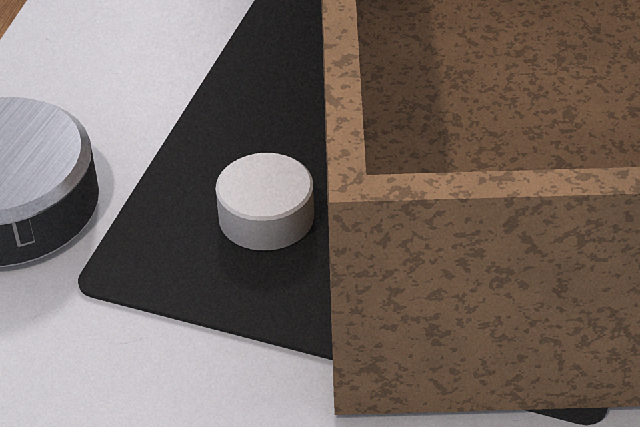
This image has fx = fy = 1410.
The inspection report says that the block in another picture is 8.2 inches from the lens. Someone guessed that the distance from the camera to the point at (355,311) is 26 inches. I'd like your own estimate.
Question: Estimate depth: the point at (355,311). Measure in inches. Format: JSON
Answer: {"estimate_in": 20.7}

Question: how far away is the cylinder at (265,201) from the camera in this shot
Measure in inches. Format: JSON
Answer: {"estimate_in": 24.7}

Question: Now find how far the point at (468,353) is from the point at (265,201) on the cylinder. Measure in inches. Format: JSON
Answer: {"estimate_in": 5.2}

